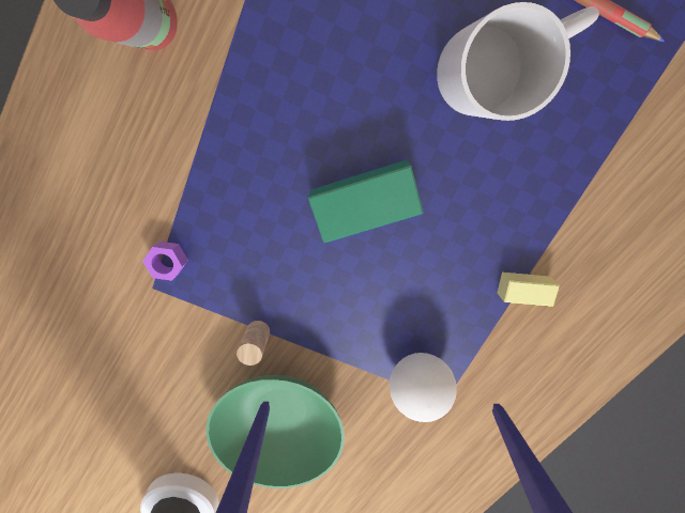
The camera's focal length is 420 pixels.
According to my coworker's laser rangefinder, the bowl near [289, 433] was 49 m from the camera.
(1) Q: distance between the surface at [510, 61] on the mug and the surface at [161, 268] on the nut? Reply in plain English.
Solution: Around 36.4cm, point to point.
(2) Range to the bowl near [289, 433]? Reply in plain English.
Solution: Roughly 48.9cm. The 49 m figure must have the wrong number or unit.
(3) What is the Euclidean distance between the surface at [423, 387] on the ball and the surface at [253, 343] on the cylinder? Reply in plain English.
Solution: About 16.5cm, straight-line.
